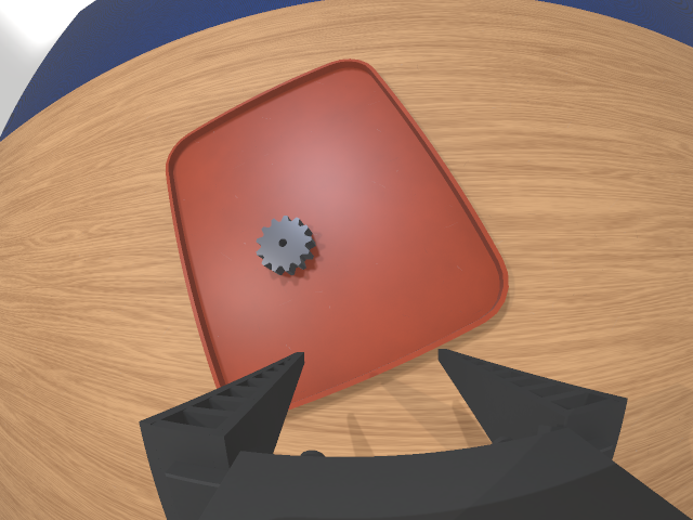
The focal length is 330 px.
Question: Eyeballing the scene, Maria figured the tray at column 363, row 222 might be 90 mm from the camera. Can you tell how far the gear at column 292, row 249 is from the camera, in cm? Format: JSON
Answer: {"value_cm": 23.5}

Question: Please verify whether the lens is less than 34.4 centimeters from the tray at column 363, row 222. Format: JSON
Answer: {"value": true}

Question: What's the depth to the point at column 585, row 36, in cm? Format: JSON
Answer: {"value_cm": 27.4}

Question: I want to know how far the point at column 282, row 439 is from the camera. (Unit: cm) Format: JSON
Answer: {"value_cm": 21.4}

